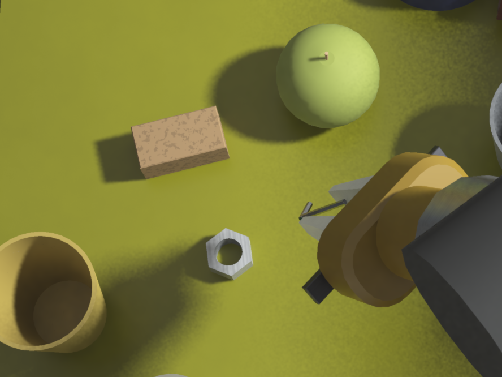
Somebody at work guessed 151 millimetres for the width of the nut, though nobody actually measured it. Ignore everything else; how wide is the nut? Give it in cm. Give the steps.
Depth ≈ 93.1 cm
Edge pixels: (207, 256), (251, 251)
Size in pixels = √((251 − 207)² + (256 − 251)²) = 44 px
Focal length ≈ 1250 px
Real size = depth × size in pixels ÷ focal length = 93.1 × 44 ÷ 1250 = 3.3 cm
